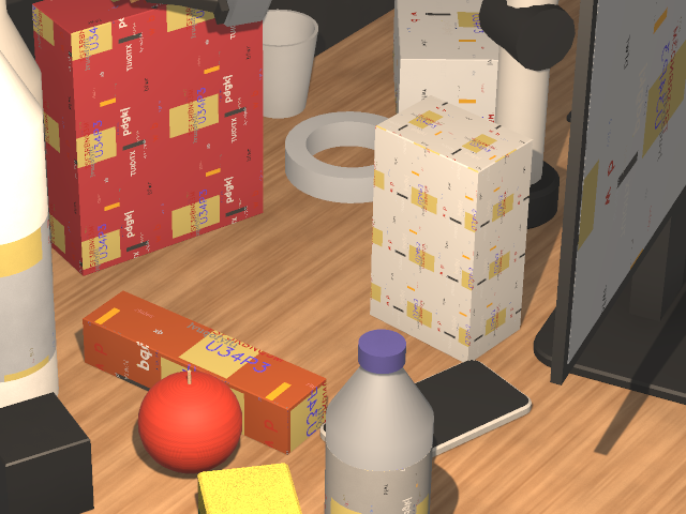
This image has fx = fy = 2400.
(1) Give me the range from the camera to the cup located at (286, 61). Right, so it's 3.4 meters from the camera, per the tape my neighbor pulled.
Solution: 3.4 meters
